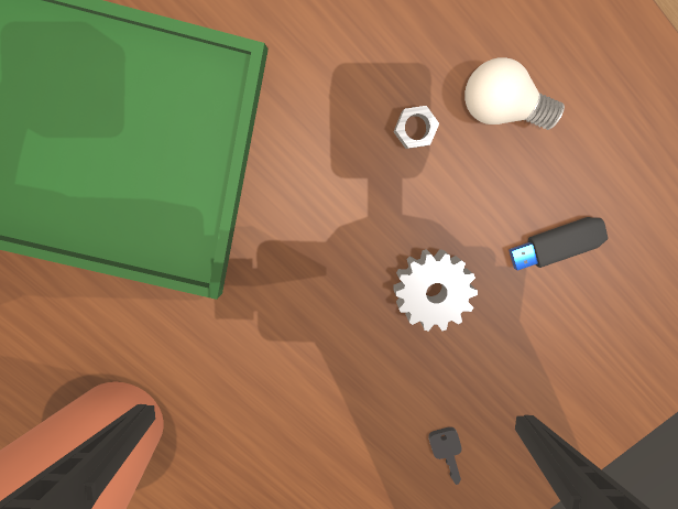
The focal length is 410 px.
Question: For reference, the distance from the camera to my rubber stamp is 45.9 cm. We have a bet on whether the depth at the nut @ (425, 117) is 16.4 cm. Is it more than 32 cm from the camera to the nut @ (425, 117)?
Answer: no

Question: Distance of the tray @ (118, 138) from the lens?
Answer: 21.7 cm

